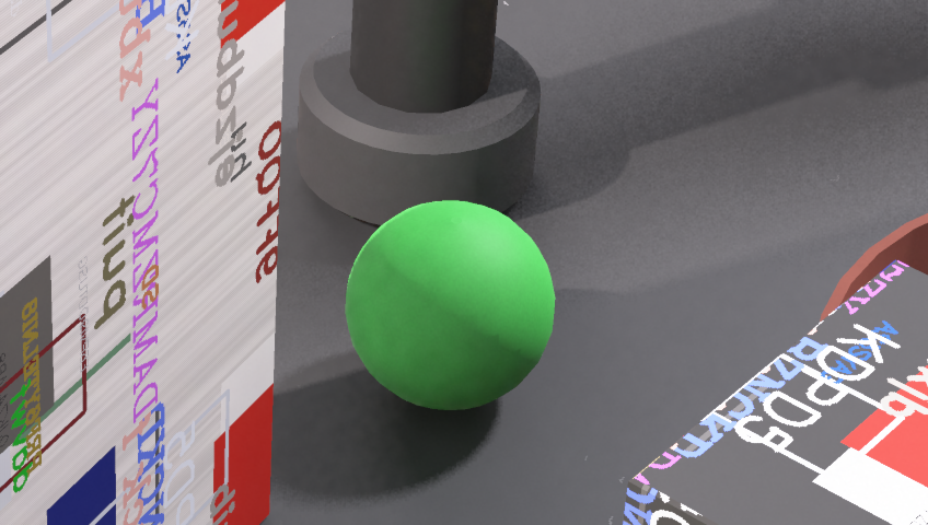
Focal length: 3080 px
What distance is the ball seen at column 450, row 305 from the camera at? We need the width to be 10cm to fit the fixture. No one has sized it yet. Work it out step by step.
Physical size ≈ 5.6 cm
Opposite edges: (375, 378), (523, 231)
Size in pixels = √((523 - 375)² + (378 - 231)²) = 209 px
Distance from the camera = focal length · physical size / size in pixels = 3080 · 5.6 / 209 = 82.5 cm
